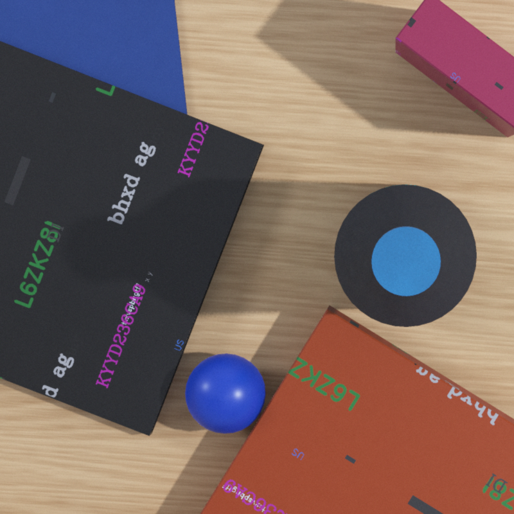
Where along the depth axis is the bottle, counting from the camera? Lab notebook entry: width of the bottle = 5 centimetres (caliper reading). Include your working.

Real size = 5.0 cm (from the question)
Edges: (355, 205), (455, 305)
Size in the image = sqrt((455 - 355)^2 + (305 - 205)^2) = 141 px
Focal length: about 1650 px
Depth = focal length * real size / size in the image = 1650 * 5.0 / 141 = 58.5 cm
